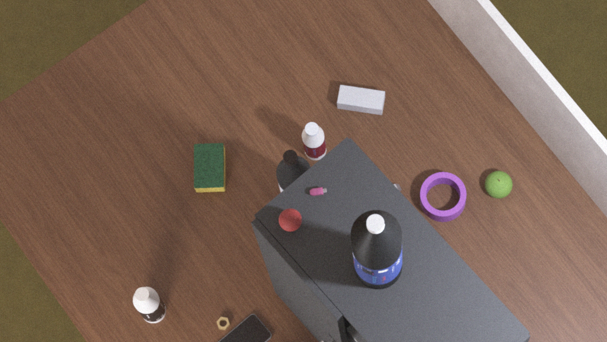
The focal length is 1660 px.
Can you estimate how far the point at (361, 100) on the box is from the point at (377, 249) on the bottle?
3.2 feet

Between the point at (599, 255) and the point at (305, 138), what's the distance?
2.3 feet

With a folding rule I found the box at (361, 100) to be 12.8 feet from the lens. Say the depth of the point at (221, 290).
12.6 feet

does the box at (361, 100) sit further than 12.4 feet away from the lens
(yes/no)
Yes

